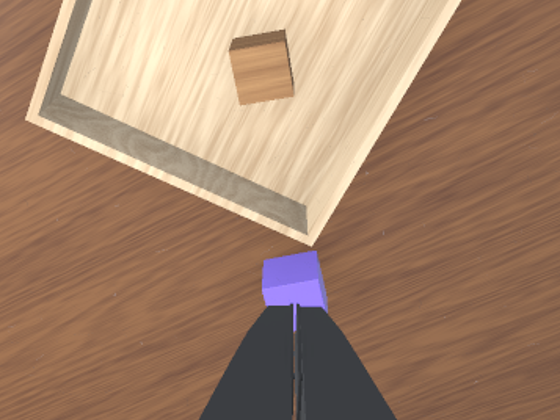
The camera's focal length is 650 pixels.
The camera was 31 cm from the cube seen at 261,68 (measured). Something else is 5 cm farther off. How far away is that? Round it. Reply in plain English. That would be 36 cm.
